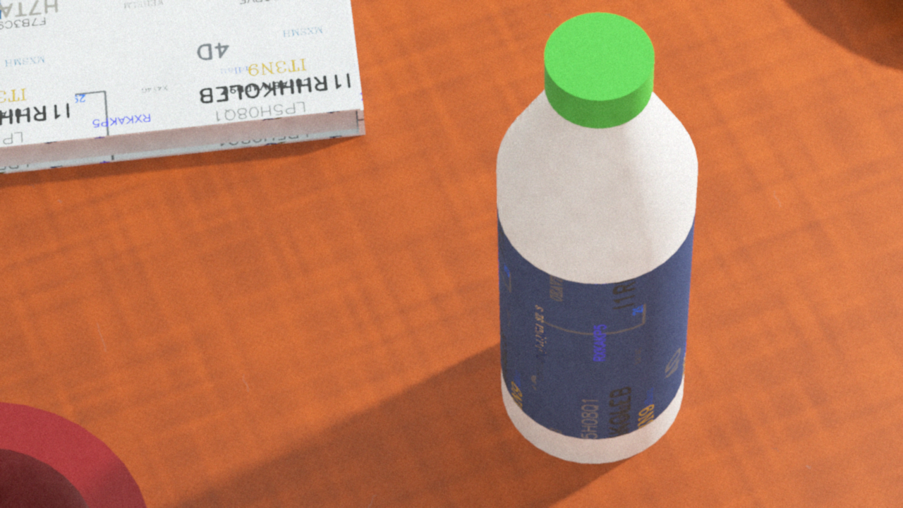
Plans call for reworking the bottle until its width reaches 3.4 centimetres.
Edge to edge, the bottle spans 5.6 centimetres.
